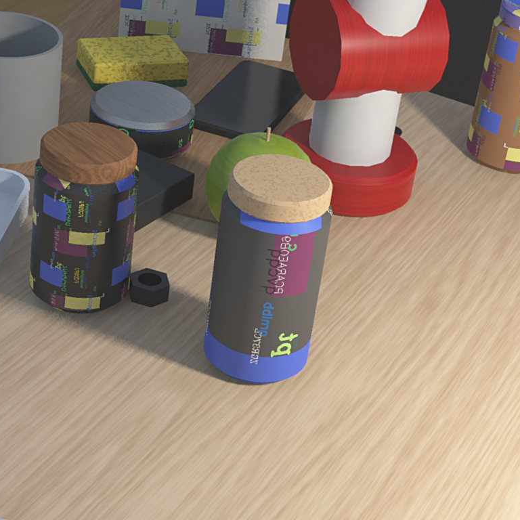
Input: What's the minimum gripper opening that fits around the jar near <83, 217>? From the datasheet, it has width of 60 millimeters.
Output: 60 millimeters
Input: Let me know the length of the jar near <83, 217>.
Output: About 115 millimeters
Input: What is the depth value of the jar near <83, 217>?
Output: About 828 millimeters
